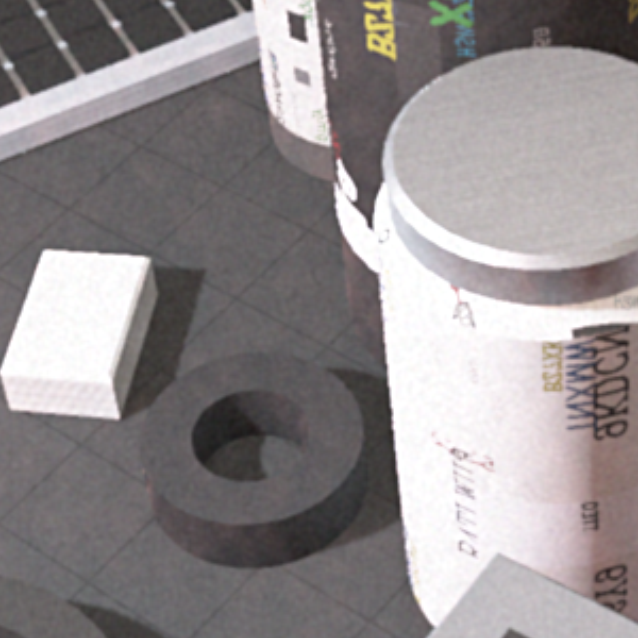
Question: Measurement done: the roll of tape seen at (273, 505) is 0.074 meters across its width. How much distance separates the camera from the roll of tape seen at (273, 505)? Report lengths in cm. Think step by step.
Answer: Real size: about 7.4 cm, as given
Endpoints: (144, 472), (364, 448)
Apparent size = sqrt((364 - 144)^2 + (472 - 448)^2) = 221 px
Focal length: about 2310 px
Depth = focal length * real size / apparent size = 2310 * 7.4 / 221 = 77.3 cm
